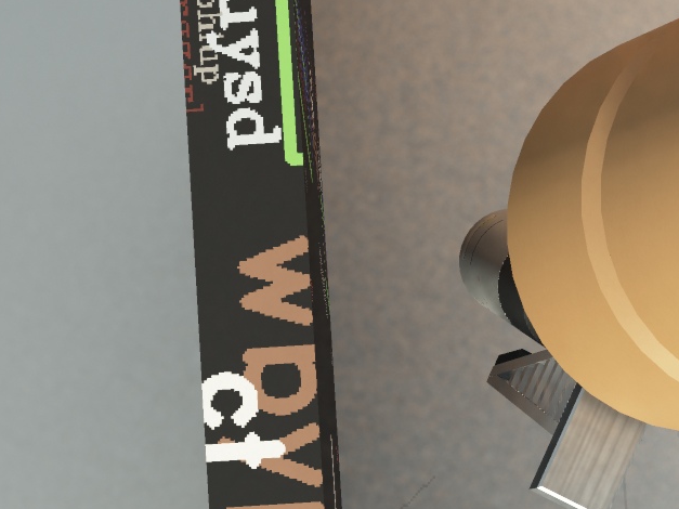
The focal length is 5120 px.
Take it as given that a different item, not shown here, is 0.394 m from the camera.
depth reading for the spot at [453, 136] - 1.169 m
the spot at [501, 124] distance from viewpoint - 1.169 m
